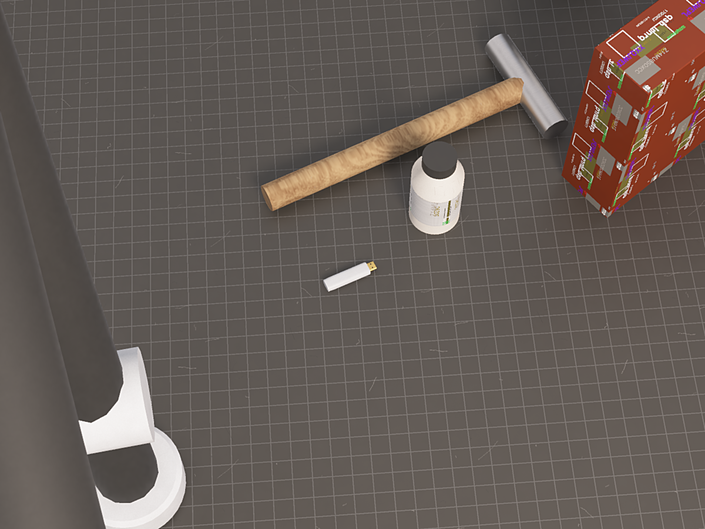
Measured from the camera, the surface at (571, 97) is 1297 millimeters away.
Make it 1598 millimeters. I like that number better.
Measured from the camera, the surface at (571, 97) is 1297 millimeters away.
